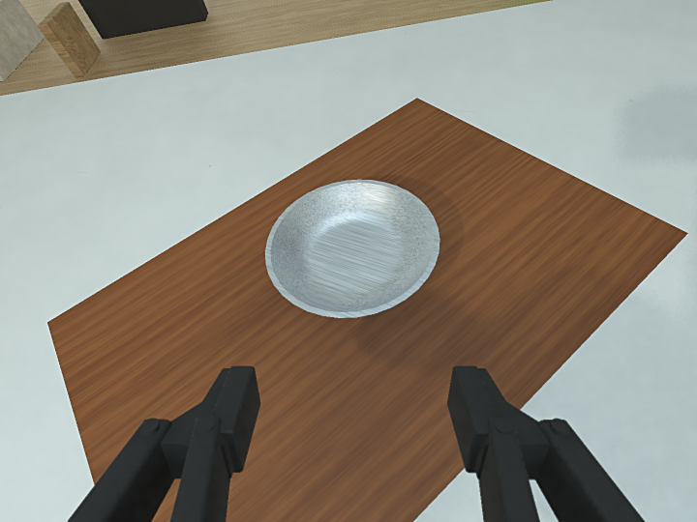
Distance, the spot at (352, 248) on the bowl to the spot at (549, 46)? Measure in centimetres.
Roughly 27.2cm.
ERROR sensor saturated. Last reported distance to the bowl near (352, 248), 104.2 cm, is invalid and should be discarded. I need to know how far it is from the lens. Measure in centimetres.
It's about 21.7cm away.
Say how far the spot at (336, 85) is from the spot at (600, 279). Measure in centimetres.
Estimated: 26cm.
